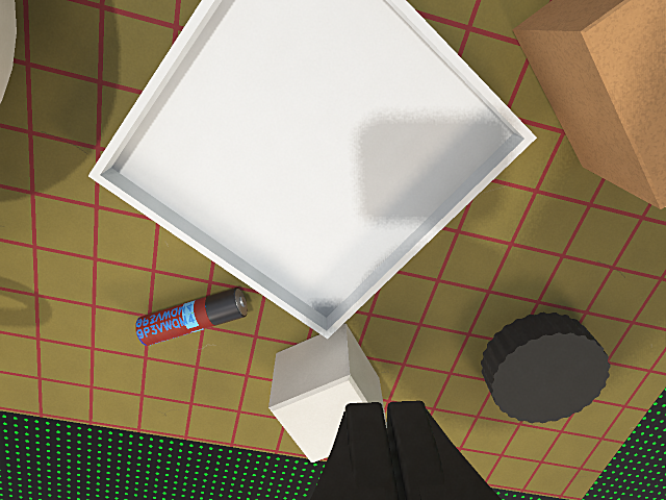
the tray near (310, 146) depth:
183 mm
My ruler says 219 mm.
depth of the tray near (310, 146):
219 mm
